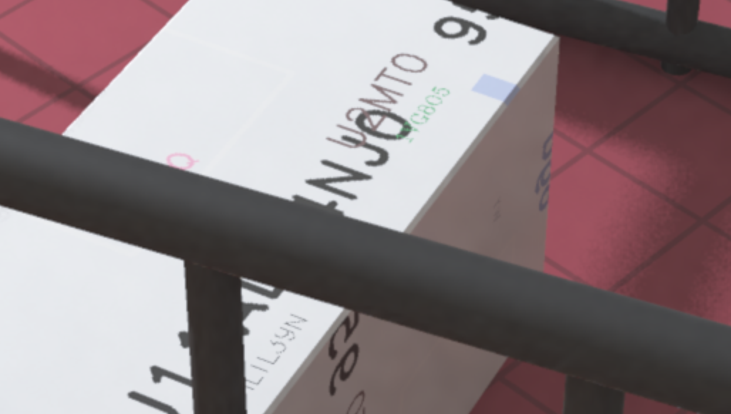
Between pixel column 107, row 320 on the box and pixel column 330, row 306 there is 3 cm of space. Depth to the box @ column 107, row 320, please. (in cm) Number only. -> 33.9
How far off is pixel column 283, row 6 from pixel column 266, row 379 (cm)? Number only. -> 7.9
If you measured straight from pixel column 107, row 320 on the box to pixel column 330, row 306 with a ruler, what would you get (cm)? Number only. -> 3
